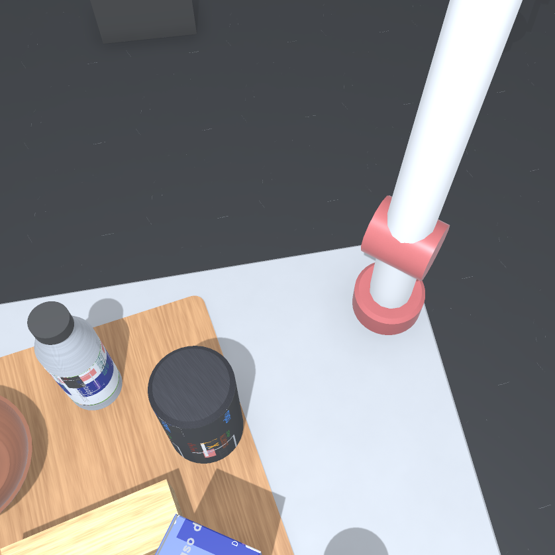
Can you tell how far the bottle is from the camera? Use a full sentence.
The bottle sits 557 mm from the camera.
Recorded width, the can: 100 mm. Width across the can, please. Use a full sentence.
Width-wise, the can comes in at 100 mm.
